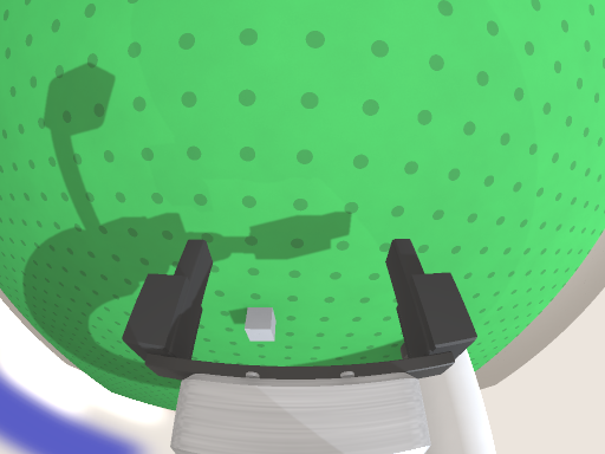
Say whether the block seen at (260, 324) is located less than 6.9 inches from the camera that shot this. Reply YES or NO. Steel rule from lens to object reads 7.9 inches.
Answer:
NO.
